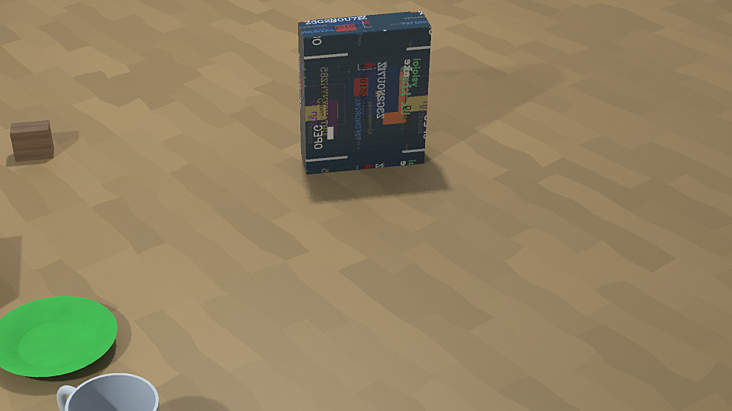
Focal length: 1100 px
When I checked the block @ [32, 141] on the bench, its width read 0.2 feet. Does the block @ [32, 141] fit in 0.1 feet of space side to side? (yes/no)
No.

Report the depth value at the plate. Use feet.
4.4 feet.

